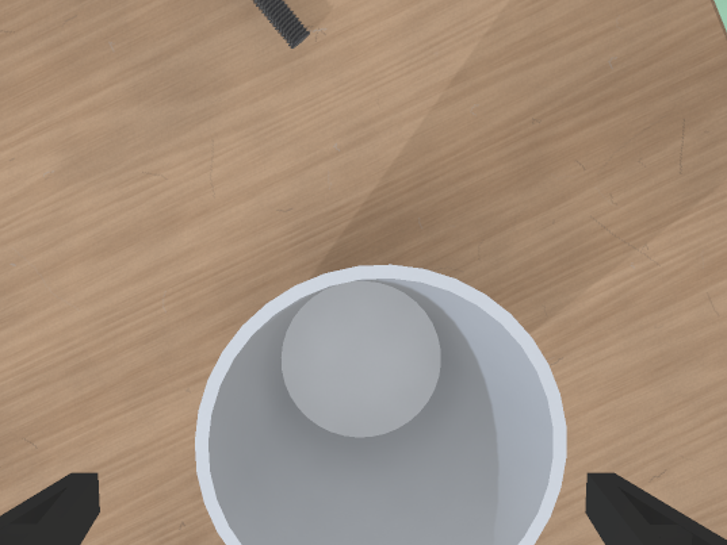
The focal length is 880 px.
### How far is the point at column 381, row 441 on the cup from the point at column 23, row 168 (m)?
0.145 metres.

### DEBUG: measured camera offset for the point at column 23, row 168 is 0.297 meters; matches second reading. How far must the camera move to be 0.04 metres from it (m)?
0.257 metres.

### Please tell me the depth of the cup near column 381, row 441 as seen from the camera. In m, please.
0.305 metres.

